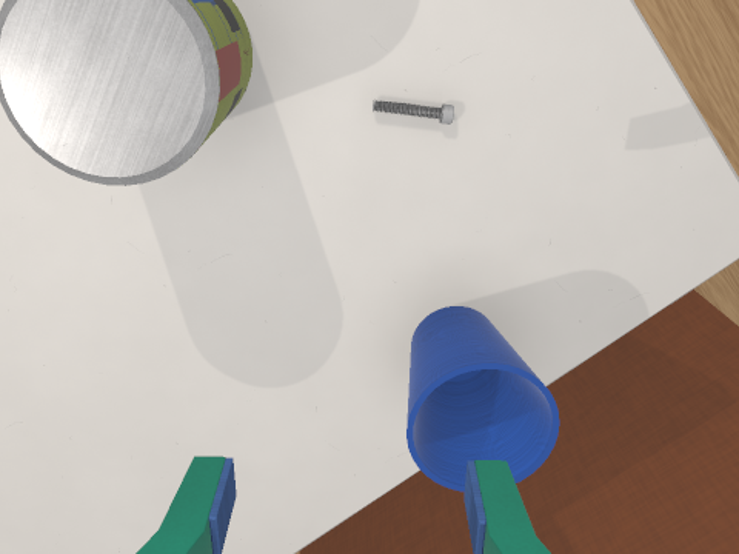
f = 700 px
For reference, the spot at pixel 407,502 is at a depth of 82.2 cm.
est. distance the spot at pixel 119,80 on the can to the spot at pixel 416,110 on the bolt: 15.3 cm
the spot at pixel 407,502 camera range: 82.2 cm
